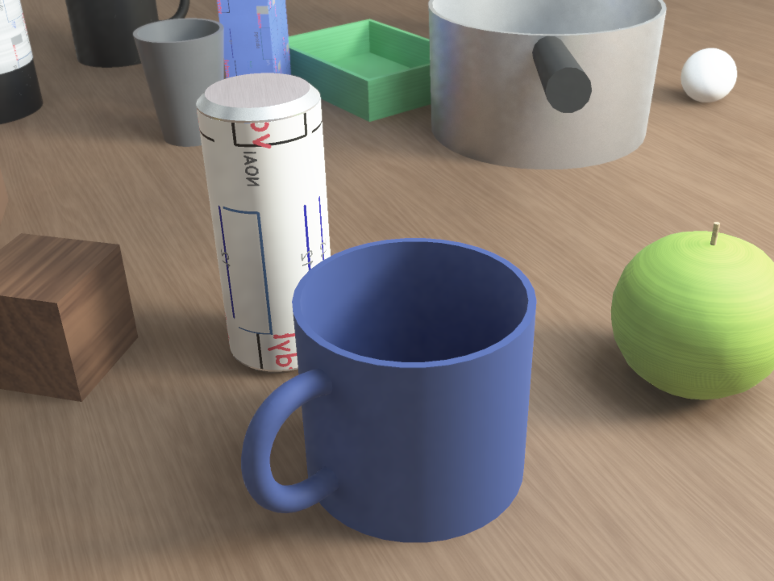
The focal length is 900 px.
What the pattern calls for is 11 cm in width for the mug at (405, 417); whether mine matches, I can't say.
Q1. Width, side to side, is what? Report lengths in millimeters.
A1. 90 mm

